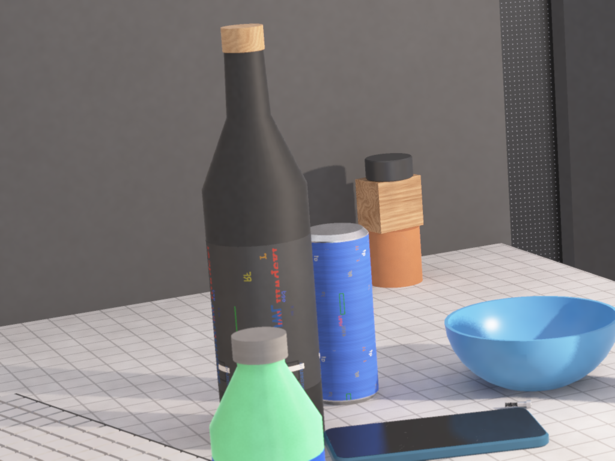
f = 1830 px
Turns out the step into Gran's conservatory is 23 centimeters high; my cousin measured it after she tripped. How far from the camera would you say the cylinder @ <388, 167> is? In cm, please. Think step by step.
Actual size ≈ 4.5 cm
Edge pixels: (365, 167), (412, 167)
Size in pixels = 412 - 365 = 47 px
Distance = focal length × actual size / size in pixels = 1830 × 4.5 / 47 = 175.2 cm
